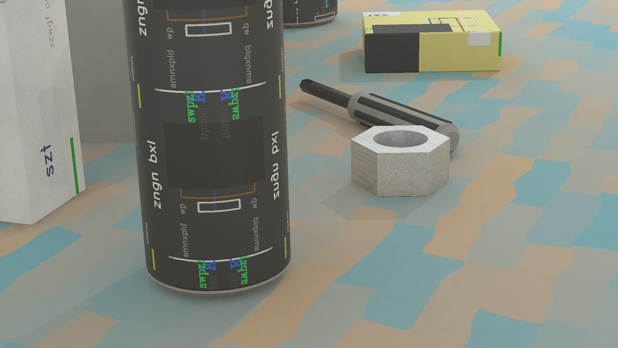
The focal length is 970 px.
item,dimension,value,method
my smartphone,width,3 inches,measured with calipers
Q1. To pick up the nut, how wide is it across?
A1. 1.7 inches.

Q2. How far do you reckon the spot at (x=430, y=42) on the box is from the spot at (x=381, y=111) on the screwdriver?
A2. 5.3 inches.

